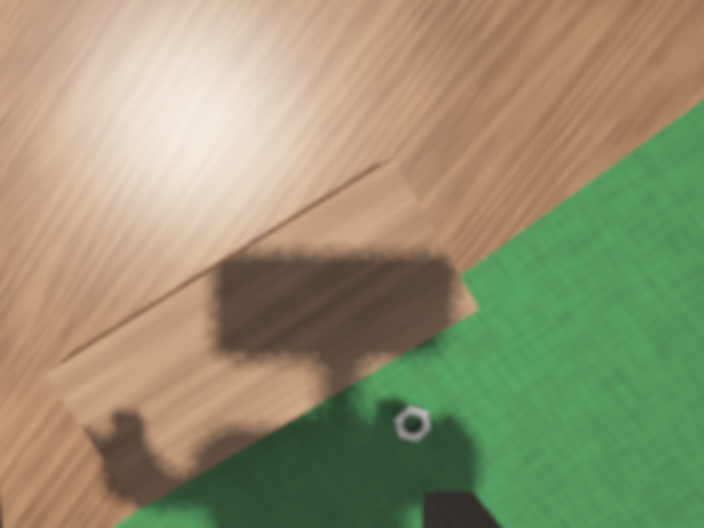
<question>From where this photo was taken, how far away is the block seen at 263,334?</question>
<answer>194 mm</answer>
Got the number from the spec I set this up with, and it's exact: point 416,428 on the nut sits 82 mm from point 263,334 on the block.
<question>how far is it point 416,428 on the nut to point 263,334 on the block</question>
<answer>82 mm</answer>
